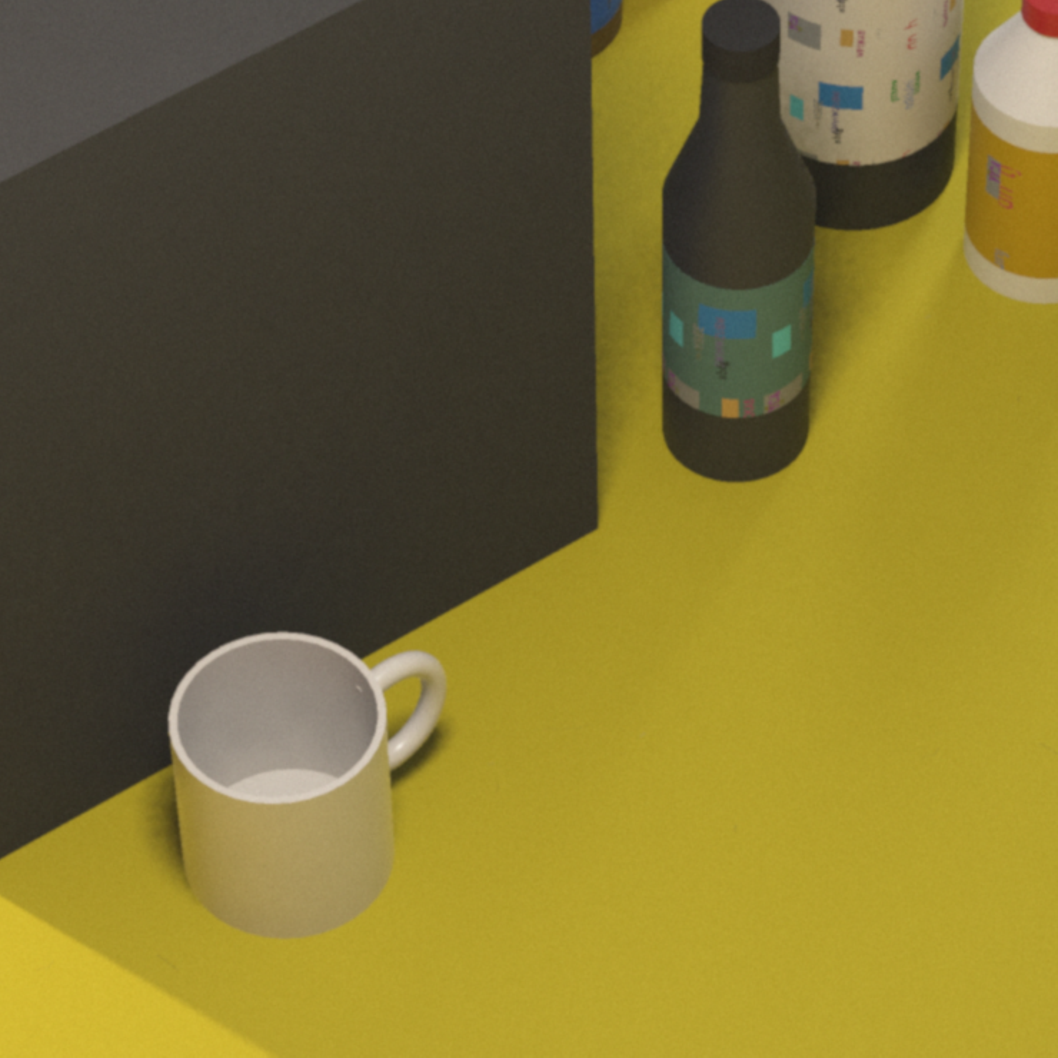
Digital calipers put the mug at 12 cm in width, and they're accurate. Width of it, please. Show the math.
Physical span = 12.0 cm (from the question)
So the width is 12.0 cm.
